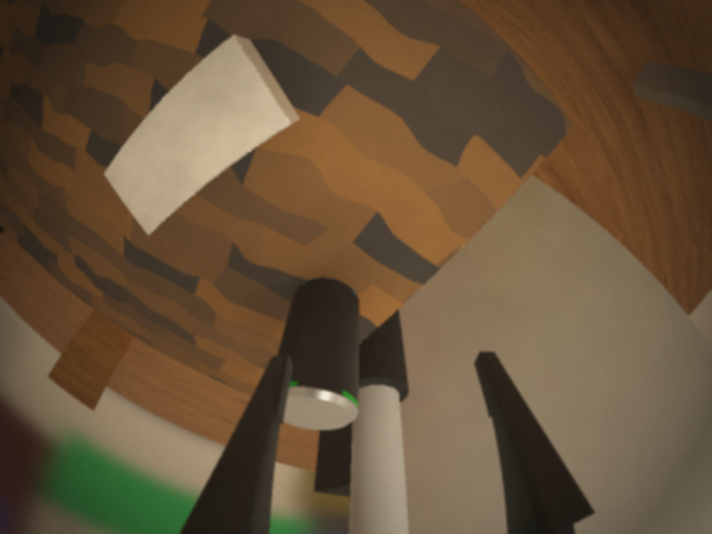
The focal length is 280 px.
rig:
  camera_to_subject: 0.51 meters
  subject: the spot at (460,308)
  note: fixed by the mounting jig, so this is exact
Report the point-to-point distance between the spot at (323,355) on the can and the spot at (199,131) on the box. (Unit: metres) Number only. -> 0.154
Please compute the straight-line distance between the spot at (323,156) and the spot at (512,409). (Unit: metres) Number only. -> 0.168
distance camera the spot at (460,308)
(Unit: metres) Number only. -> 0.51
